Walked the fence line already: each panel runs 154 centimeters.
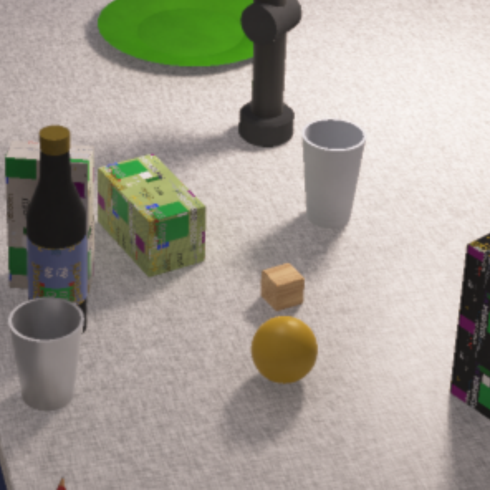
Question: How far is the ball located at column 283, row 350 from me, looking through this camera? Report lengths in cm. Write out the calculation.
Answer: Real size ≈ 6.4 cm
Endpoints: (252, 350), (317, 350)
Apparent size = 317 − 252 = 65 px
Focal length ≈ 1730 px
Depth = focal length × real size ÷ apparent size = 1730 × 6.4 ÷ 65 = 170.3 cm
